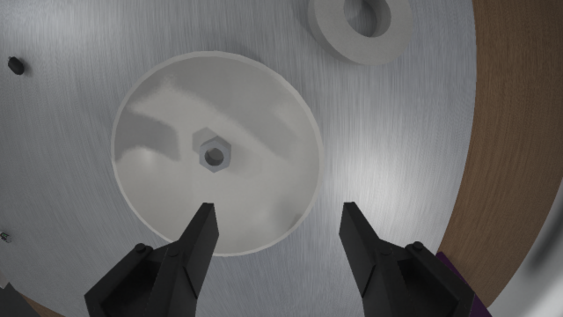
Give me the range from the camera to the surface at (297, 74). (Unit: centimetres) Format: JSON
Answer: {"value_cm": 13.6}
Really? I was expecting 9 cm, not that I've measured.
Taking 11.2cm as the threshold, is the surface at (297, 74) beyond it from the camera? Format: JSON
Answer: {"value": true}
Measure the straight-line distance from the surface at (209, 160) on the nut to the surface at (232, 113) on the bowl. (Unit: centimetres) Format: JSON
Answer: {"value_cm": 3.4}
